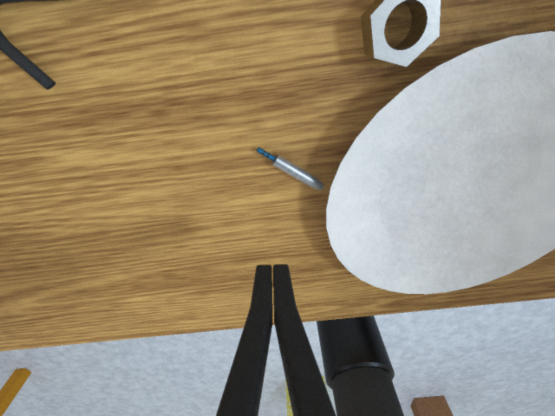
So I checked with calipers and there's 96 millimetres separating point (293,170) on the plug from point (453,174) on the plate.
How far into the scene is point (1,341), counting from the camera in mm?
The camera is 250 millimetres from point (1,341).

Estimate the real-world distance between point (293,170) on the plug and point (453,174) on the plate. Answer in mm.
You said it's 96 millimetres.

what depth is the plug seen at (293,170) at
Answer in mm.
148 millimetres from the camera.

